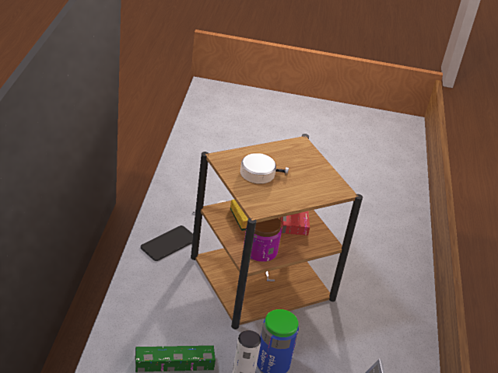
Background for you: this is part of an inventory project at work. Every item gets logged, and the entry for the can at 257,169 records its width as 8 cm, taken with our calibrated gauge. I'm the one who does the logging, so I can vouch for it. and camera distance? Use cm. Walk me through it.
Real size = 8.0 cm, as given
Edge pixels: (240, 169), (275, 169)
Size in the image = 275 - 240 = 35 px
Focal length ≈ 810 px
Distance from the camera = focal length × real size / size in the image = 810 × 8.0 / 35 = 185.1 cm
